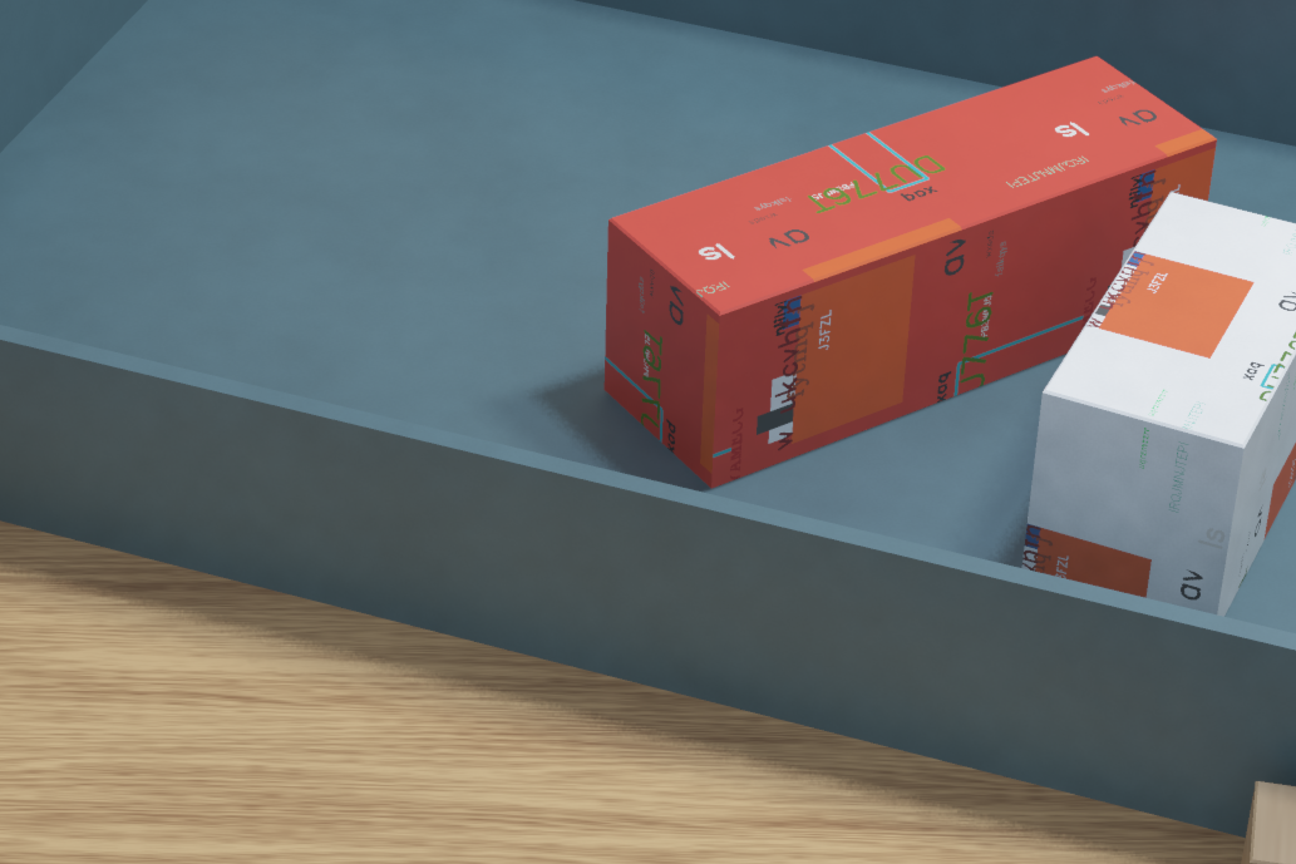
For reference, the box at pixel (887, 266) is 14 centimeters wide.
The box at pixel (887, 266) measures 14 centimeters across.
